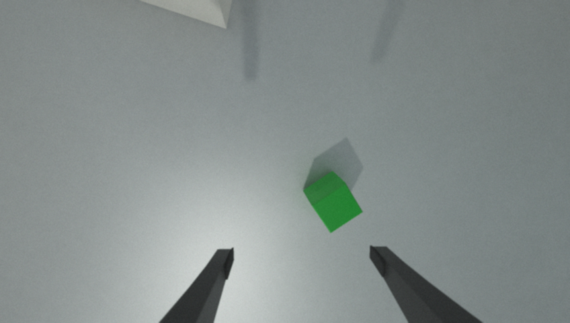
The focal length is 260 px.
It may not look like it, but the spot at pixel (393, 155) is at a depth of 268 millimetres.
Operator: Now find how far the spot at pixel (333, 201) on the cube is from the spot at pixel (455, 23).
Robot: About 201 millimetres
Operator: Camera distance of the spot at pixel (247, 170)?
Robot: About 248 millimetres
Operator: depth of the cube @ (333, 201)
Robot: About 230 millimetres
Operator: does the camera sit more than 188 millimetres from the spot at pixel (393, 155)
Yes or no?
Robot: Yes
